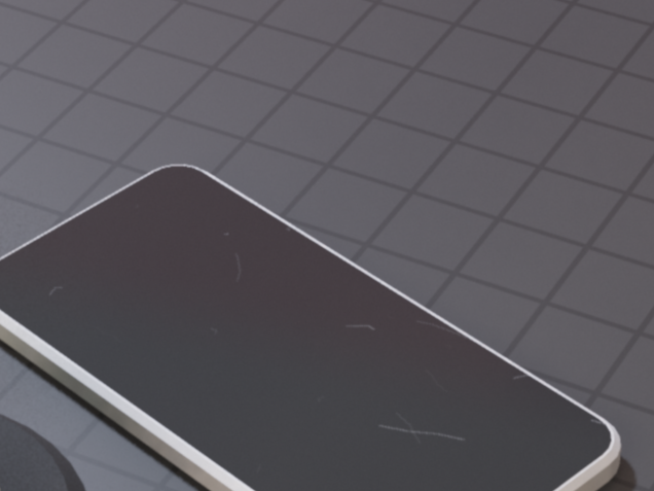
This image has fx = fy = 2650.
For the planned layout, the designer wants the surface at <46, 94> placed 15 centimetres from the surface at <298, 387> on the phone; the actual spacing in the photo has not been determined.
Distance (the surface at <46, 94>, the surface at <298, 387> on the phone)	14.4 centimetres.
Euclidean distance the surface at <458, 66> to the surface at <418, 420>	14.9 centimetres.
